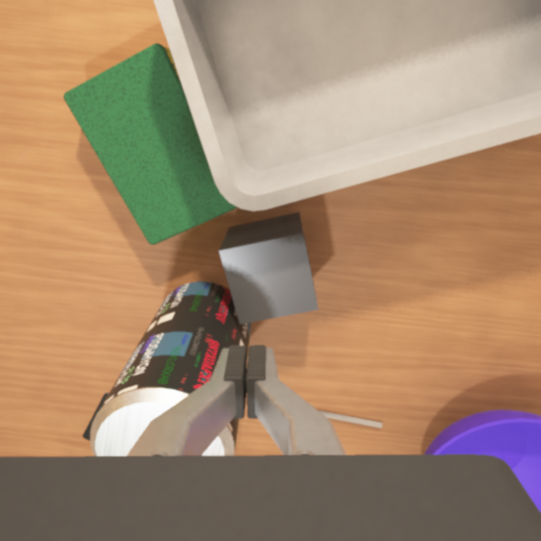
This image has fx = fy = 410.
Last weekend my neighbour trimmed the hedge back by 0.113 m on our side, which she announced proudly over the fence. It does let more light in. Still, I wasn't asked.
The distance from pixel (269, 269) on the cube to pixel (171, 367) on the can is 0.076 m.
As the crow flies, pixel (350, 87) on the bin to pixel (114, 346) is 0.24 m.
